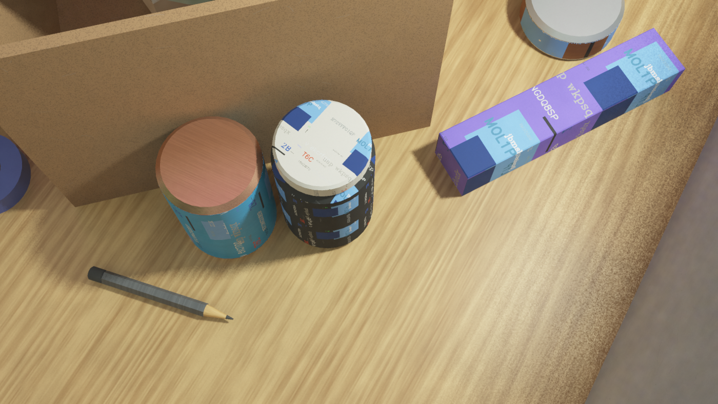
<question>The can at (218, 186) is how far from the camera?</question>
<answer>55 centimetres.</answer>
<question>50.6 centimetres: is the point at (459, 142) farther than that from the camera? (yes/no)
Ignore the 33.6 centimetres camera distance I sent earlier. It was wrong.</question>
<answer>Yes.</answer>
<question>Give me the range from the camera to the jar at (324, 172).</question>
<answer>53.8 centimetres.</answer>
